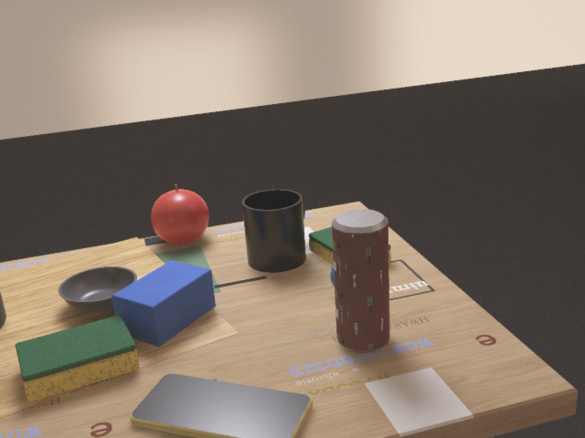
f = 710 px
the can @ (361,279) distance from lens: 0.658 meters
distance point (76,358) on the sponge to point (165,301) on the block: 0.105 meters
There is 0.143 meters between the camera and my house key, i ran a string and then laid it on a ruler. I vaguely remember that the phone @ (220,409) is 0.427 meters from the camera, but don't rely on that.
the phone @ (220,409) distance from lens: 0.612 meters
